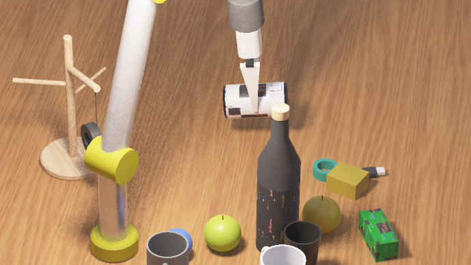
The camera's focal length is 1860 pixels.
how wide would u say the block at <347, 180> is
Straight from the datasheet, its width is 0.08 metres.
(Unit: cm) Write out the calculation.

Actual span ≈ 8.0 cm, as given
No estimate is needed, so the answer is 8.0 cm.
